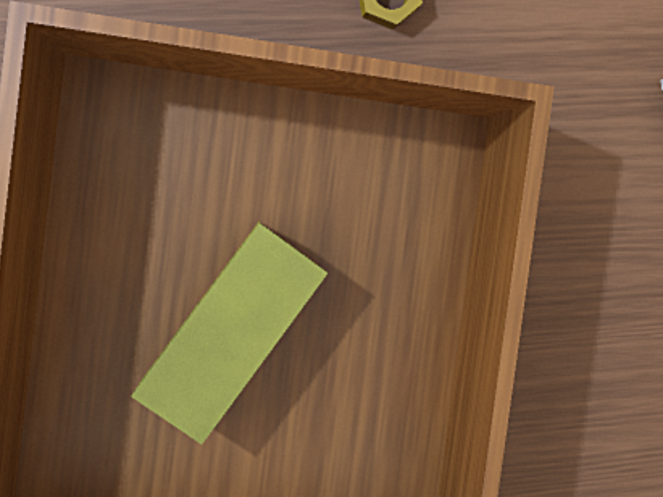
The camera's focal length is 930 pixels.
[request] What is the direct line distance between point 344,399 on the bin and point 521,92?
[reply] Straight line: 0.162 m.
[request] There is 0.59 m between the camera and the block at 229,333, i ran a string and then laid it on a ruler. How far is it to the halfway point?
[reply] It works out to 0.295 m.
